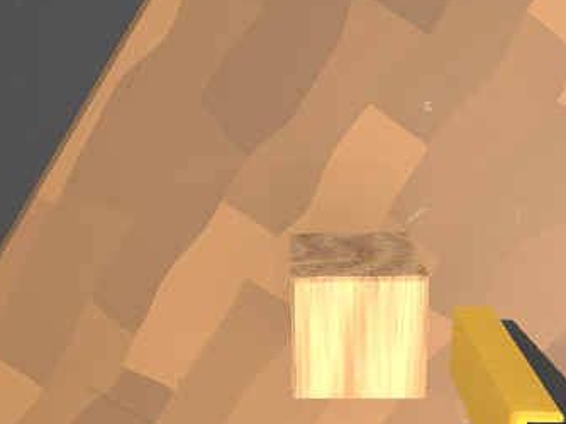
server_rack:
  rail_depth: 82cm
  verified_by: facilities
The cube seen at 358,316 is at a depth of 18cm.
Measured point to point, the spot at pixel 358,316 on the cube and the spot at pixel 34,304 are 11cm apart.
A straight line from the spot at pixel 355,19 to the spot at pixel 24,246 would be 12cm long.
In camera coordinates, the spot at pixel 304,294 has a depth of 17cm.
